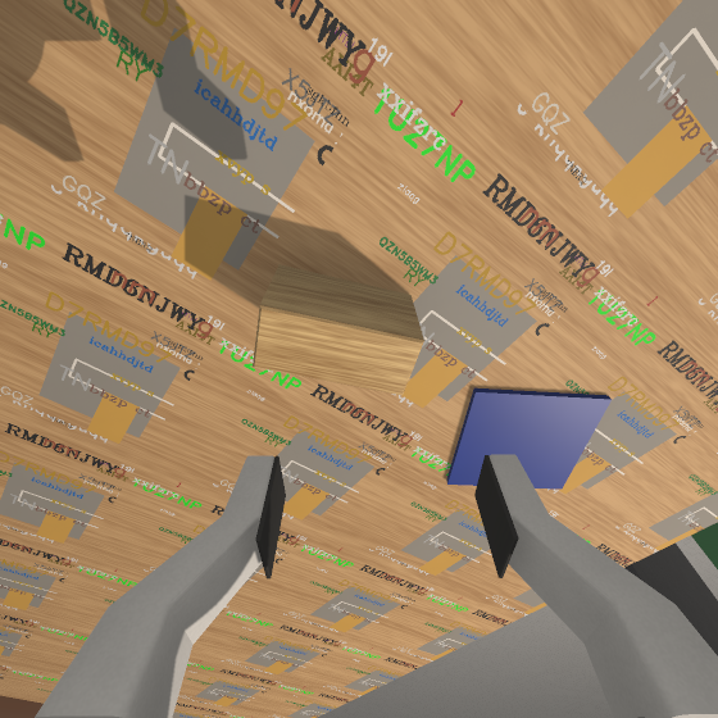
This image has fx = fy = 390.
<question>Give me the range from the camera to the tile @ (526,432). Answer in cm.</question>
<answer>29.6 centimetres</answer>
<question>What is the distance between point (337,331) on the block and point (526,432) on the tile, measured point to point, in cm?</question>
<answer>19 centimetres</answer>
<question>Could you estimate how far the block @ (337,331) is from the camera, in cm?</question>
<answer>18.7 centimetres</answer>
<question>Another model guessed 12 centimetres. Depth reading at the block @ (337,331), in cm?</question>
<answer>18.7 centimetres</answer>
